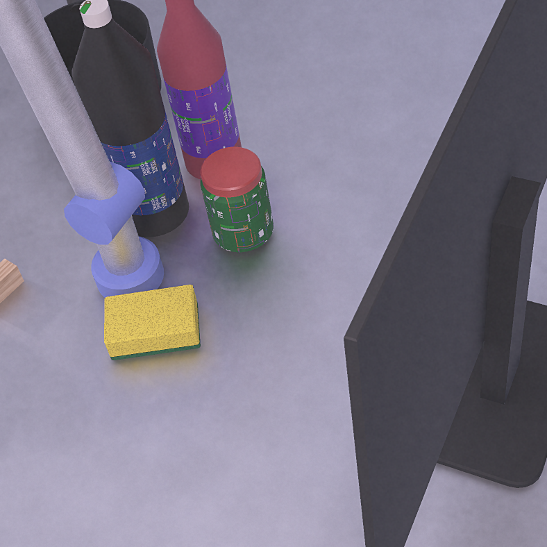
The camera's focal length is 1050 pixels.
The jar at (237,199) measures 7.3 cm across.
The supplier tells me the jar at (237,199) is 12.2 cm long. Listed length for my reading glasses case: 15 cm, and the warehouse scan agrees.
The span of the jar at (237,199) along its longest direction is 12.2 cm.
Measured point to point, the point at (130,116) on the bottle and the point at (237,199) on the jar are 14.8 cm apart.
